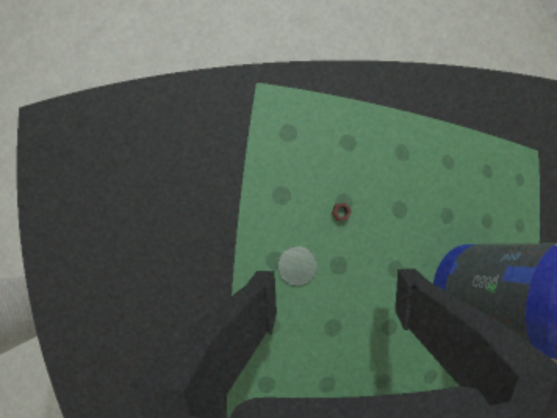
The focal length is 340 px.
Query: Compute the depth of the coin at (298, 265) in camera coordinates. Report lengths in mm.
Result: 189 millimetres.
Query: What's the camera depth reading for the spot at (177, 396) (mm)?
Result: 75 millimetres.
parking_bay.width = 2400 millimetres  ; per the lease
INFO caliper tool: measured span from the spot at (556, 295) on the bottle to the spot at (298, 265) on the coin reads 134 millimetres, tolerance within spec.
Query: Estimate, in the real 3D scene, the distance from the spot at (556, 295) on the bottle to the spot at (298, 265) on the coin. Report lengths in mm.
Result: 134 millimetres.
